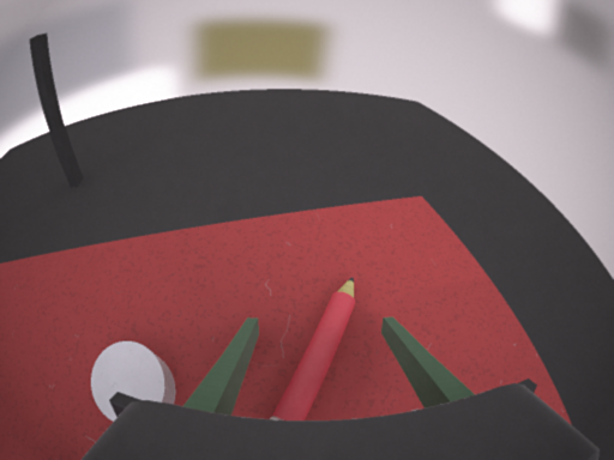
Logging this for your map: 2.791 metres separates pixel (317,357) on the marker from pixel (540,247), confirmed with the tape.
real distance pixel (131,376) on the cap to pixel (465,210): 2.379 metres
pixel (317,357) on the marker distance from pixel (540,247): 2.791 metres
